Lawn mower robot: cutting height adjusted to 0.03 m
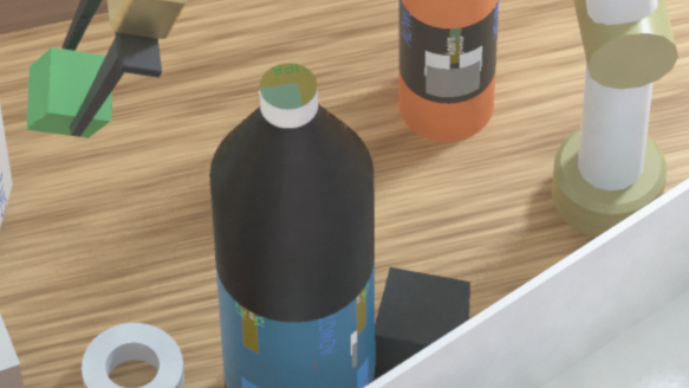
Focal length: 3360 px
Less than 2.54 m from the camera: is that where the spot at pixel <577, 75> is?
Yes.

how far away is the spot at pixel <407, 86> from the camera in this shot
2.07 m.

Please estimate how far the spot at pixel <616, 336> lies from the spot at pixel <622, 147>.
0.11 m.

